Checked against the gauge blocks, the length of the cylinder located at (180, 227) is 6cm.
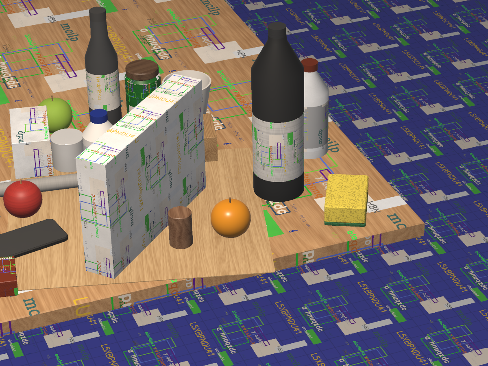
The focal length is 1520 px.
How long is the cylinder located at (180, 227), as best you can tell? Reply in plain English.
Based on your figure, 6cm.
